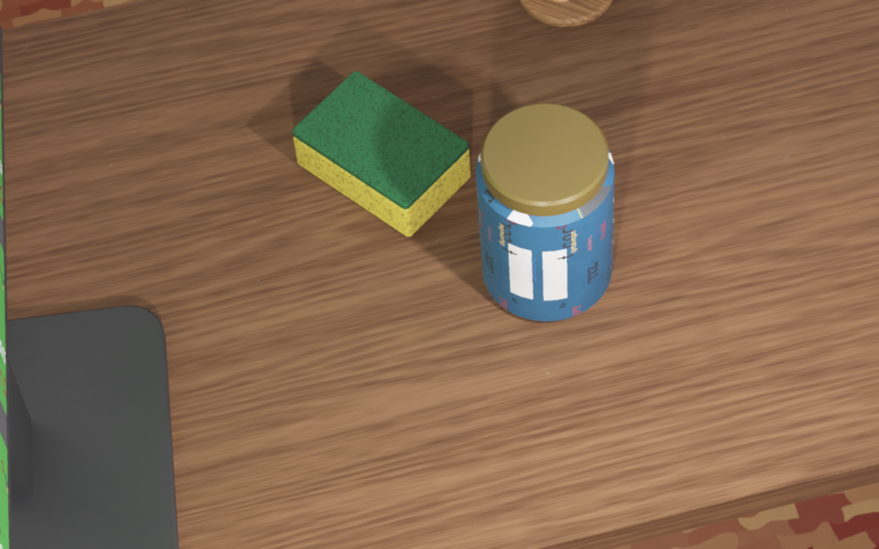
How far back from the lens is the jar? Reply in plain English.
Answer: 150 cm.
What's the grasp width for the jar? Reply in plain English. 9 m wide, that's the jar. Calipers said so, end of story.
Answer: About 9 cm, going by the photo. Is 9 m a typo?
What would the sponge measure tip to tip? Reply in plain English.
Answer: Somewhere around 11 cm.
